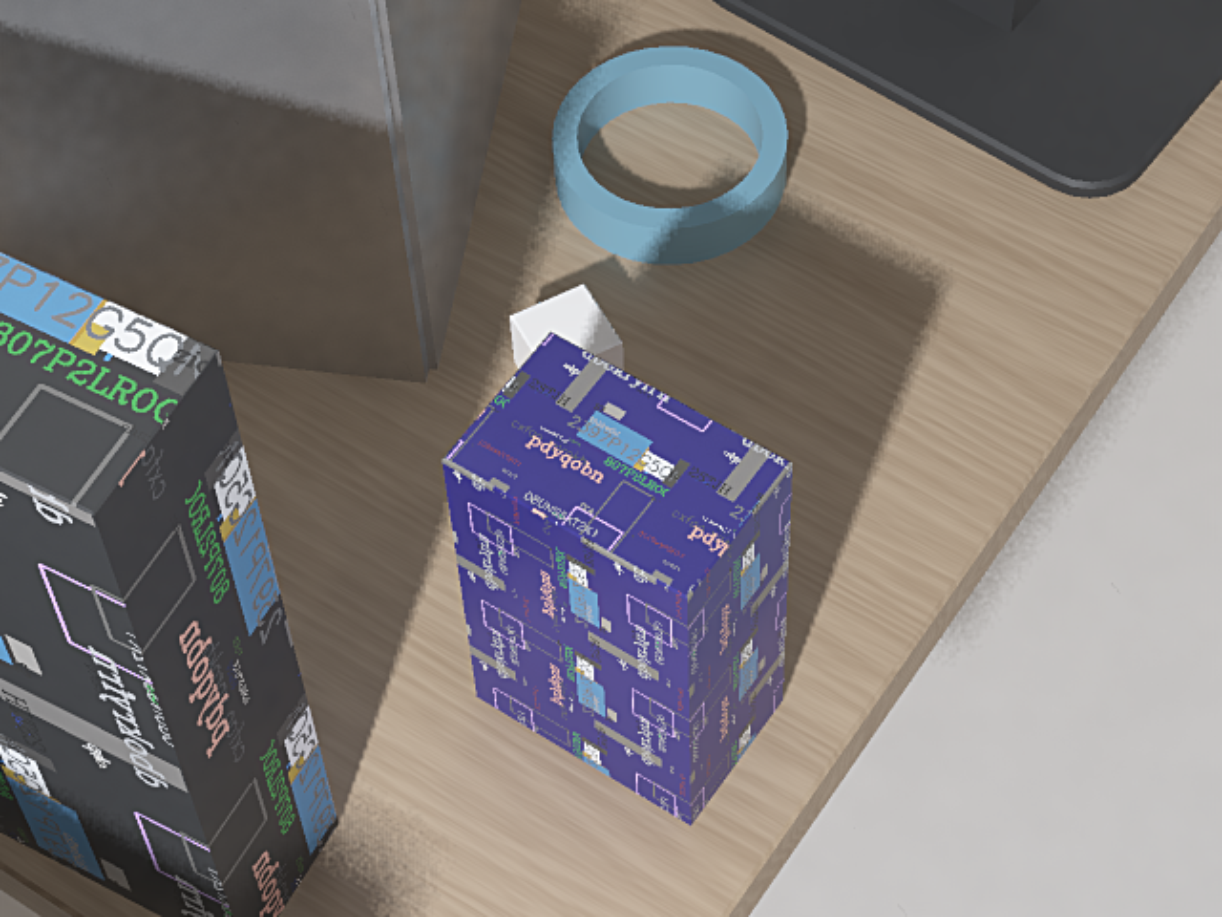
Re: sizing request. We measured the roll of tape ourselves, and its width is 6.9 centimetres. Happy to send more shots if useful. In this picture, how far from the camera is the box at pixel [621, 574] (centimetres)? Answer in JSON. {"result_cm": 65.2}
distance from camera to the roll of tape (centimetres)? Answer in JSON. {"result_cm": 86.9}
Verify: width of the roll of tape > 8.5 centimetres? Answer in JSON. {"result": false}
